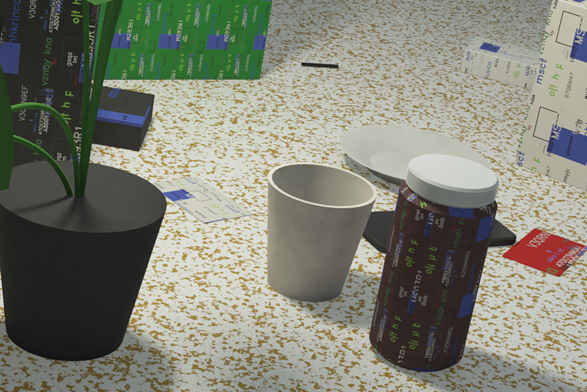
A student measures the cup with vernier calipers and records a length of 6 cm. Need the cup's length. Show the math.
Physical span: about 6.0 cm (from the question)
No estimate is needed, so the answer is 6.0 cm.
